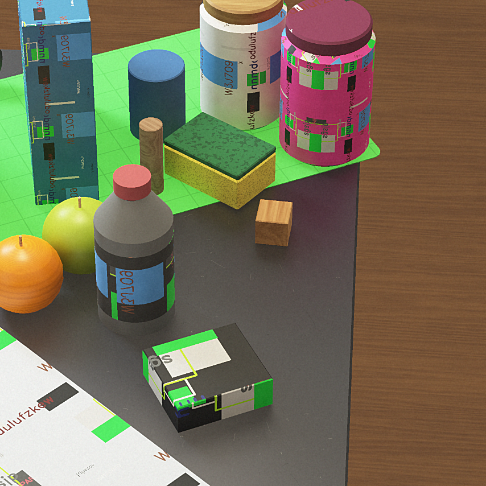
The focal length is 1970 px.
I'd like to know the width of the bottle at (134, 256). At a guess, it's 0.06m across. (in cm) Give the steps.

Depth ≈ 157.6 cm
Endpoints: (95, 251), (173, 249)
Span in pixels = sqrt((173 - 95)^2 + (251 - 249)^2) = 78 px
True span = depth * span in pixels / focal length = 157.6 * 78 / 1970 = 6.2 cm
